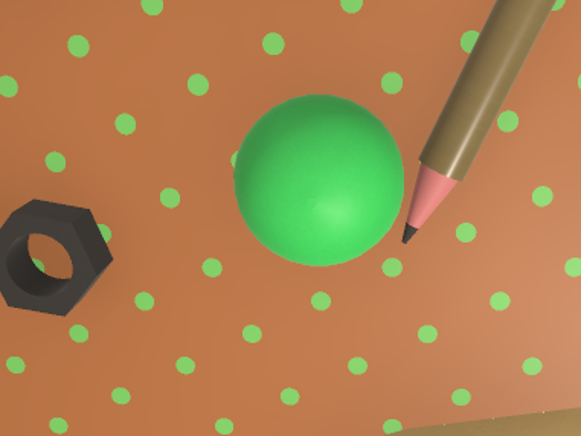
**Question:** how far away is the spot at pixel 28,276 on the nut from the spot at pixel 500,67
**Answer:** It comes to 0.132 m.

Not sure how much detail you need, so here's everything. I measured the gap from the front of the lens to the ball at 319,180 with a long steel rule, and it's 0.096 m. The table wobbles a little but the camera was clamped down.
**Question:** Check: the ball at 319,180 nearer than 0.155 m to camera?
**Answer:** yes

